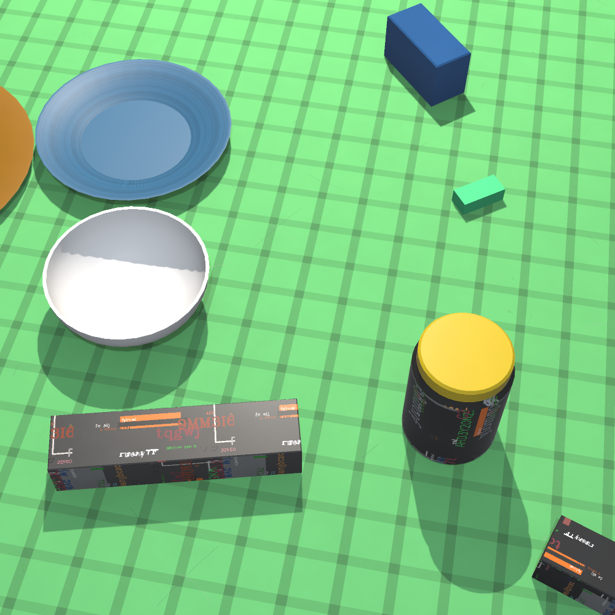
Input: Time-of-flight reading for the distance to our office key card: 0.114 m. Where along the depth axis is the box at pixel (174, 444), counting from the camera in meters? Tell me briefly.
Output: Maybe 0.806 m.
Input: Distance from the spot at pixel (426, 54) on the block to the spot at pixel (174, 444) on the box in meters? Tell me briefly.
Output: That's roughly 0.483 m.
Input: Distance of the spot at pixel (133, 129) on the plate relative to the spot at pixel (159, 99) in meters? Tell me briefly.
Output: It's about 0.047 m.
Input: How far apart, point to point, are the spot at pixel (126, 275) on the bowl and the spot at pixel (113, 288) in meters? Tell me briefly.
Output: About 0.018 m apart.
